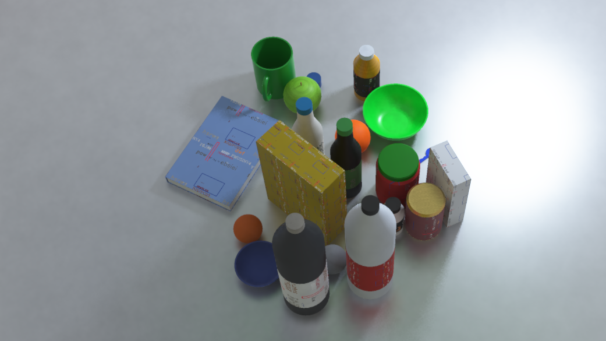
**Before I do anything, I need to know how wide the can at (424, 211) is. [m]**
I'd put it at 0.07 meters.

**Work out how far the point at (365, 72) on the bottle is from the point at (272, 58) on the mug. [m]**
Around 0.23 meters, point to point.

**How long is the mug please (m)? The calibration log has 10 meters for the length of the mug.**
About 0.13 meters, going by the photo. Is 10 meters a typo?

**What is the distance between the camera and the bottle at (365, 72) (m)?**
The depth is 1.83 meters.

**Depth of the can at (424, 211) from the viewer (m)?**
Close to 1.66 meters.

